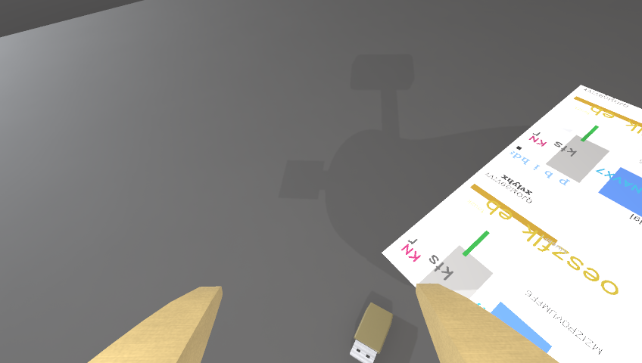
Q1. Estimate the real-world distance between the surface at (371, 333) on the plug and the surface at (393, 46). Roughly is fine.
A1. around 0.35 m

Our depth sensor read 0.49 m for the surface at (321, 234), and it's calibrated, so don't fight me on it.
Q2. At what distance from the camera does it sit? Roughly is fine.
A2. 0.49 m

